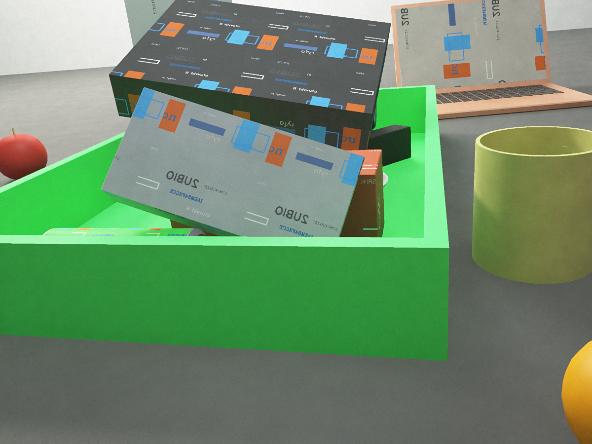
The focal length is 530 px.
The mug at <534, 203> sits 373 mm from the camera.
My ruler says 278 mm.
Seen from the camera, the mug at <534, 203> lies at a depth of 278 mm.
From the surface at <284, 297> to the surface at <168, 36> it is 336 mm.
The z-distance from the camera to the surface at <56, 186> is 414 mm.
